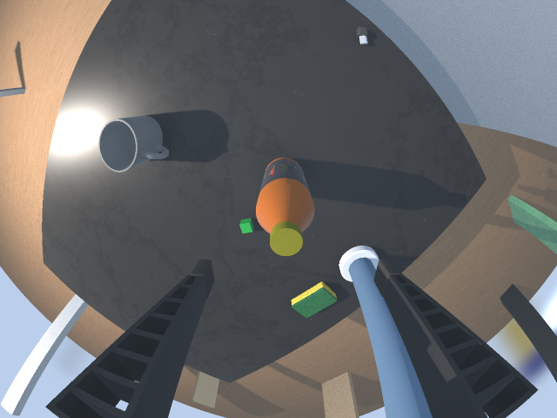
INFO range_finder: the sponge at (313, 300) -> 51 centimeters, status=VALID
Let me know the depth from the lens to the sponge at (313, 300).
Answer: Measured from the camera, the sponge at (313, 300) is 51 centimeters away.
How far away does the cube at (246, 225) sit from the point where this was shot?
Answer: Seen from the camera, the cube at (246, 225) lies at a depth of 44 centimeters.
